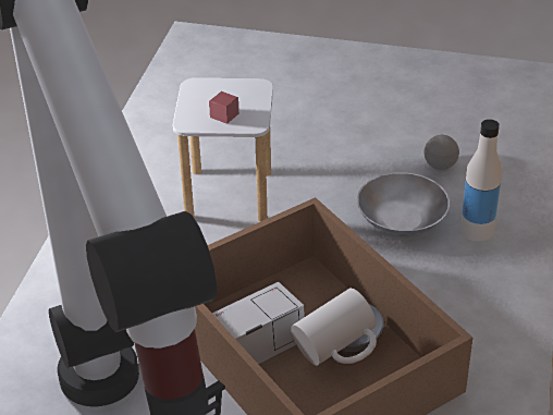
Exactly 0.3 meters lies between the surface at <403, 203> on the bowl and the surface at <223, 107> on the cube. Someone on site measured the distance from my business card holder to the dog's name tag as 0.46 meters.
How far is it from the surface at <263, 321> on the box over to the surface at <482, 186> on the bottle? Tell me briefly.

It comes to 0.35 meters.

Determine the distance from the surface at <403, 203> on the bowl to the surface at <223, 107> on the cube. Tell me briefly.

That's given as 0.3 meters.

